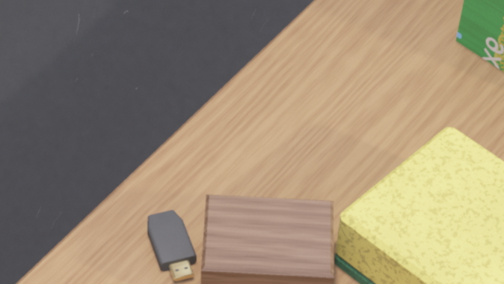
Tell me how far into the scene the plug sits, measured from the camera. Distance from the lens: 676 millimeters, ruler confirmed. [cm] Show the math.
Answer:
Distance from the camera = 67.6 cm (as stated)
So the depth is 67.6 cm.
